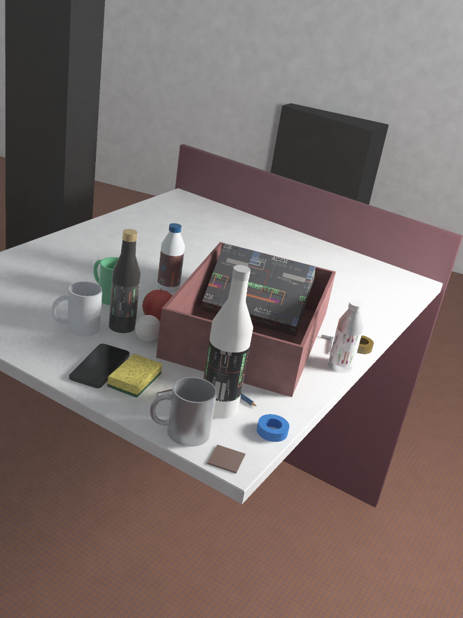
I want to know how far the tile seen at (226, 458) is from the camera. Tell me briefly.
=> Roughly 1.29 m from the viewpoint.
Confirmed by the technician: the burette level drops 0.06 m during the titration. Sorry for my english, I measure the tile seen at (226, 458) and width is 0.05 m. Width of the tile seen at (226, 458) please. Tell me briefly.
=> 0.05 m
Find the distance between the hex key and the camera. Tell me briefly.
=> 1.55 m.
